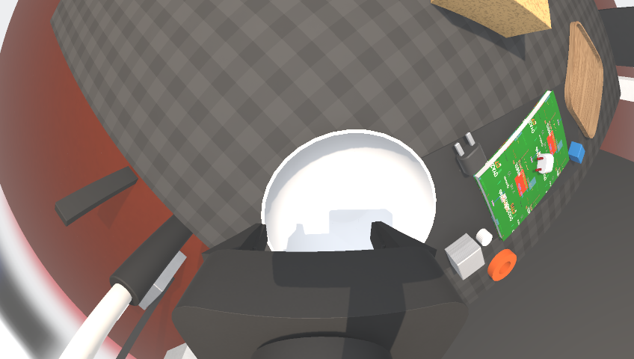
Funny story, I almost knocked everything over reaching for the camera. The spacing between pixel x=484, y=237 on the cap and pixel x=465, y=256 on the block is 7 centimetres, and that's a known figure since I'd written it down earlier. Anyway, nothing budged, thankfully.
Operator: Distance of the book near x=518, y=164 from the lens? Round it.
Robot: Roughly 32 centimetres
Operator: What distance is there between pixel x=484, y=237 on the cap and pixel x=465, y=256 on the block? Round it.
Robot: 7 centimetres
